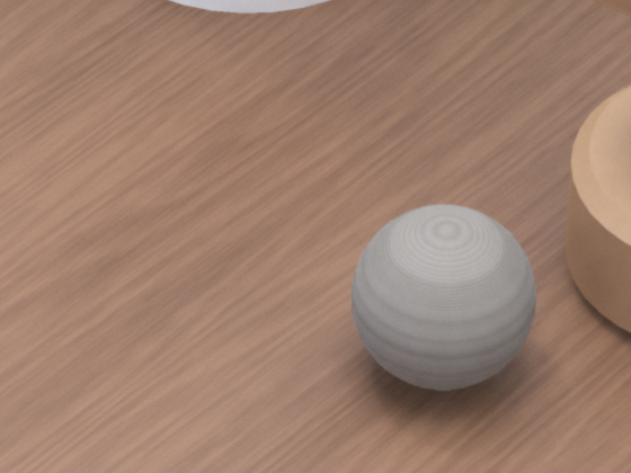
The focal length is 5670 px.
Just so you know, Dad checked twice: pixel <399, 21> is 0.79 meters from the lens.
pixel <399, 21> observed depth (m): 0.79
